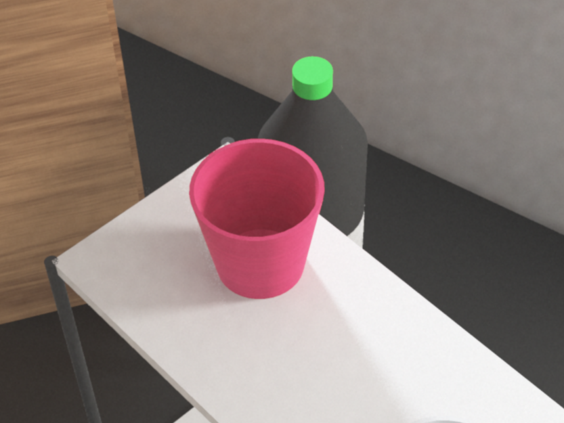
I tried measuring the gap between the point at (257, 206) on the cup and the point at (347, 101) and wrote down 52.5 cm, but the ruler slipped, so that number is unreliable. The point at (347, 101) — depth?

127.3 cm

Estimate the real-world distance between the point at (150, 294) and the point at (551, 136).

49.9 cm

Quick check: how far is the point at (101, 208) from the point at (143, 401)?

17.8 cm

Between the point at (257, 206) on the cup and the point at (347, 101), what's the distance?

49.2 cm

